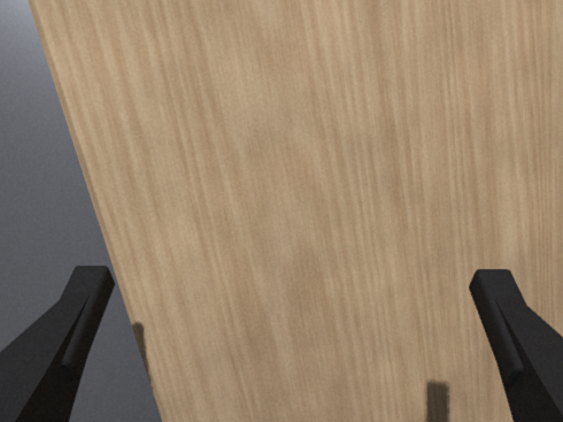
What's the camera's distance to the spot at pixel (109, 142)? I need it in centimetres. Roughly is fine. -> 13 cm.
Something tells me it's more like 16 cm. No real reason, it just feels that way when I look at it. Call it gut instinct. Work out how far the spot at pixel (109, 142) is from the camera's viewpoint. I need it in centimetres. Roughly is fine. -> 13 cm.
